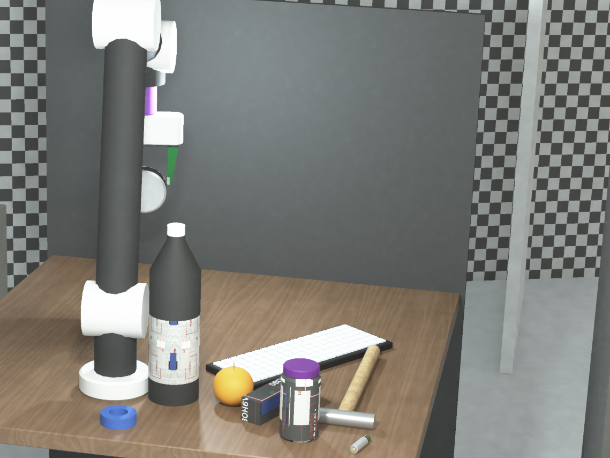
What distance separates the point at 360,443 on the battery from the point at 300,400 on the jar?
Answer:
Around 0.4 feet, point to point.
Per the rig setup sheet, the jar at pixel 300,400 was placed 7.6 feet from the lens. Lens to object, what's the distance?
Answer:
Based on your figure, 7.6 feet.
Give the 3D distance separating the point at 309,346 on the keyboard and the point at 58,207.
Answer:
It comes to 2.5 feet.
